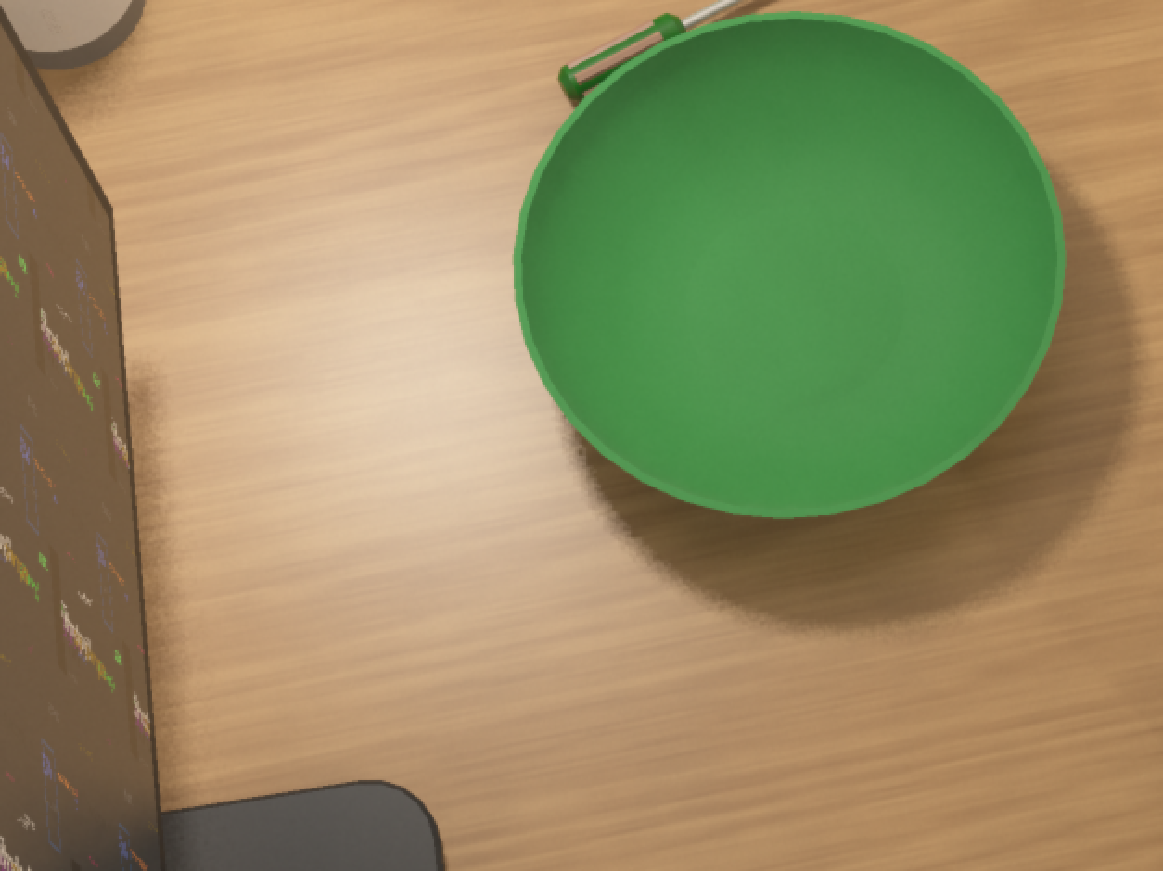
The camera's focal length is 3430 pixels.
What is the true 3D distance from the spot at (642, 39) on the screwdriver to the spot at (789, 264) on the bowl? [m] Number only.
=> 0.1
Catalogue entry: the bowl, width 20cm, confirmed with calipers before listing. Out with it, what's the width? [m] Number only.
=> 0.2
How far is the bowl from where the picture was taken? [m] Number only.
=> 1.3
